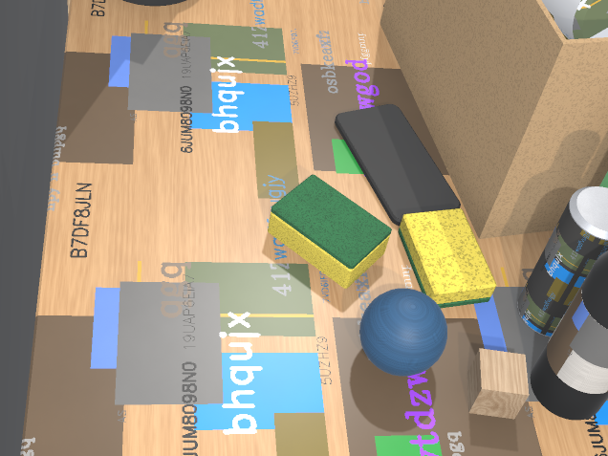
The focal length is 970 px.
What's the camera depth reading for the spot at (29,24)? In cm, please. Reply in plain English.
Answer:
About 119.1 cm from the camera.
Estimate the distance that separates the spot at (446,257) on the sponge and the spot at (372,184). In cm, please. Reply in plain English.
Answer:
Looks like 11 cm.
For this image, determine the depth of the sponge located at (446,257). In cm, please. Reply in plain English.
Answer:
Around 80.2 cm.
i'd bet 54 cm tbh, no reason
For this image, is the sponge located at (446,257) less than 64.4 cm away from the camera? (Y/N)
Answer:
N
